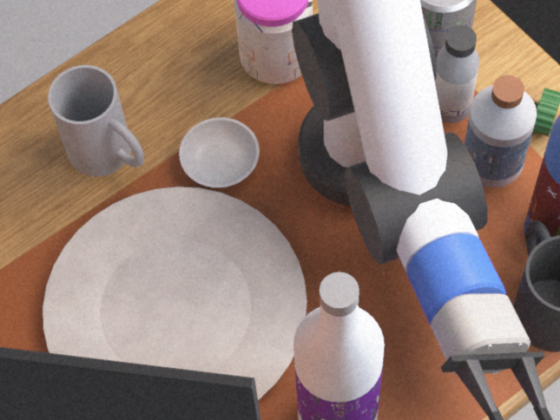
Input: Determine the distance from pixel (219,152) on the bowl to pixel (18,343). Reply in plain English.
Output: Looks like 28.9 cm.
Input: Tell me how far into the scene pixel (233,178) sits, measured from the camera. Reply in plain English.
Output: I'd estimate 140.9 cm.
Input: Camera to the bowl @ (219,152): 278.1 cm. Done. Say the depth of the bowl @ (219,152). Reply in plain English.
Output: I'll go with the given 278.1 cm.
